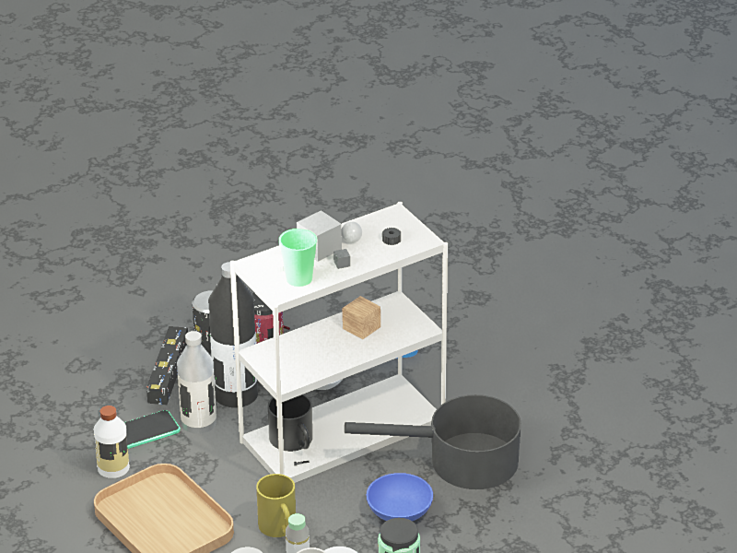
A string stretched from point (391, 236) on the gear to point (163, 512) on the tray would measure 0.67 m.
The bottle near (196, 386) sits 4.56 m from the camera.
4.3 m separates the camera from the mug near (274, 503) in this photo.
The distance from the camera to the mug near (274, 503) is 4.3 m.
